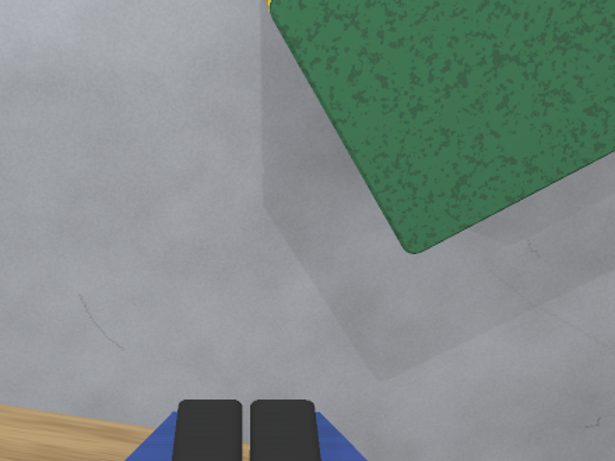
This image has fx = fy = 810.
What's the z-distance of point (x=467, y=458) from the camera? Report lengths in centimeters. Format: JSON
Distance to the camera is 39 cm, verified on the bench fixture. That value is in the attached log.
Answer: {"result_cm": 39}
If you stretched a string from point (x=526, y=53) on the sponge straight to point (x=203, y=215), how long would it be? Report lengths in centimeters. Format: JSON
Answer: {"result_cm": 13.4}
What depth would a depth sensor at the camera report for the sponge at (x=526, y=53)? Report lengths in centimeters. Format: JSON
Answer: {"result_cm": 25.5}
